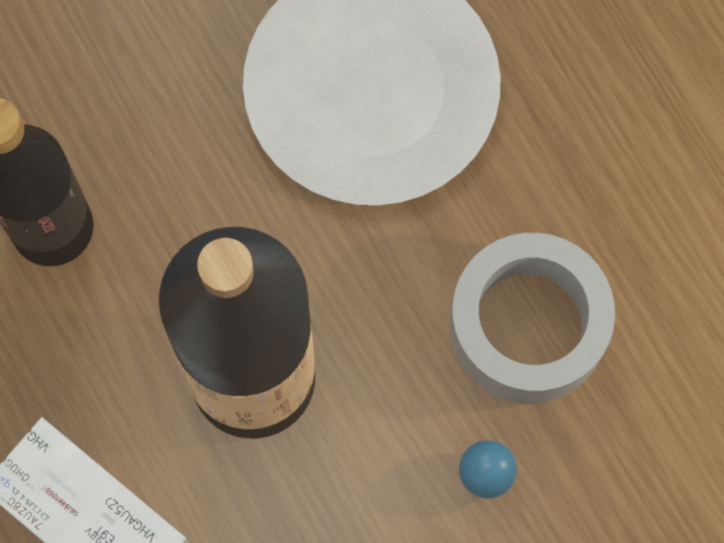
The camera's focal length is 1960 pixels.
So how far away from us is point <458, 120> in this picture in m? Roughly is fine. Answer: roughly 1.42 m
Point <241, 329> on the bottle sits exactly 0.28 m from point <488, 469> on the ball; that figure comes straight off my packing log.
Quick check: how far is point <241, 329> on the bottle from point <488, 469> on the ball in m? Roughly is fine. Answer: 0.28 m
